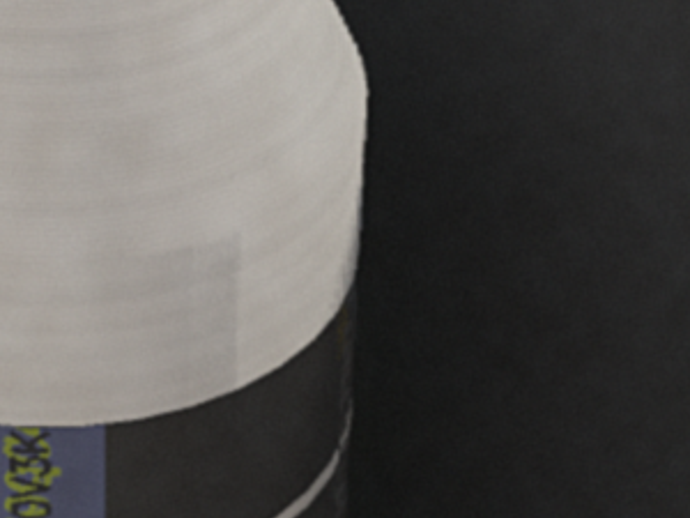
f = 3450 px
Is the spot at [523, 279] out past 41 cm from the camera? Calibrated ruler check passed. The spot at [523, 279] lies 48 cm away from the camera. Yes
